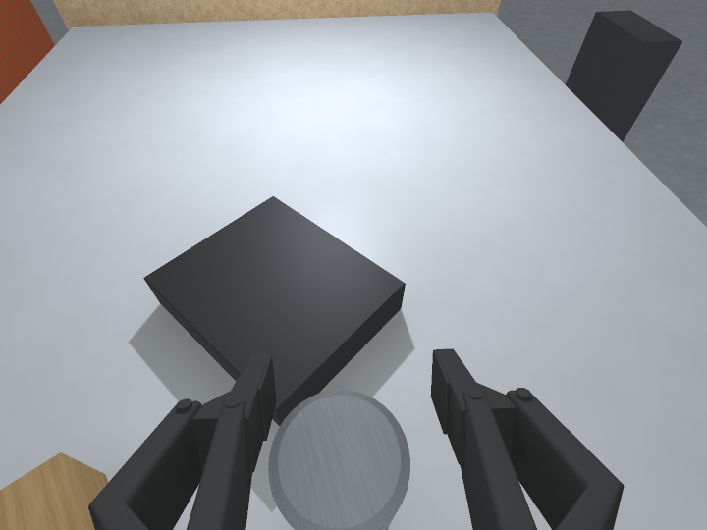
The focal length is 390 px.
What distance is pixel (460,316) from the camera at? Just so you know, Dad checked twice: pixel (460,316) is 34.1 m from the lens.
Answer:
It looks closer to 34.1 cm, so I'd double-check that 34.1 m.
